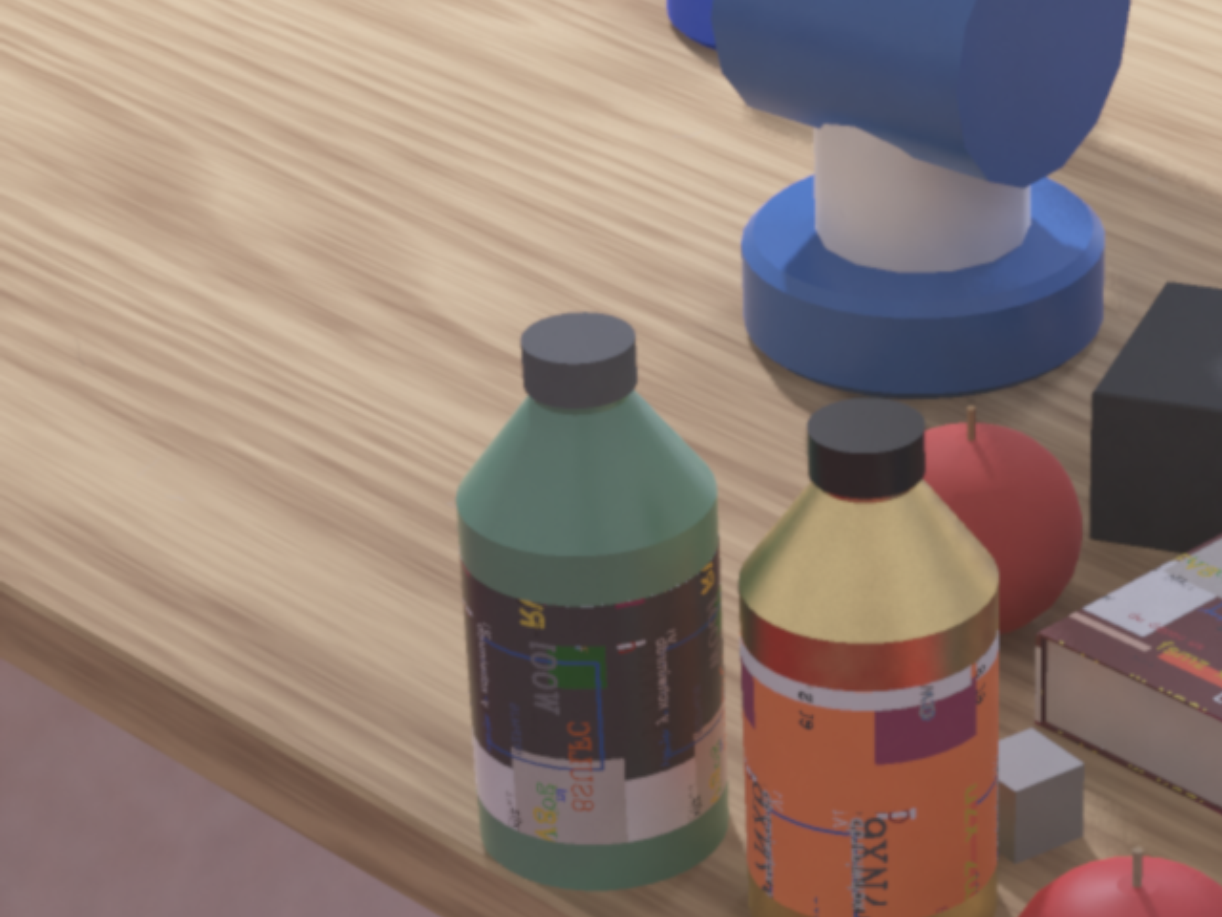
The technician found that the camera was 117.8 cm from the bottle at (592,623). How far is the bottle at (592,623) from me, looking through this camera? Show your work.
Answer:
Distance ~ 117.8 cm (as stated)
So the depth is 117.8 cm.
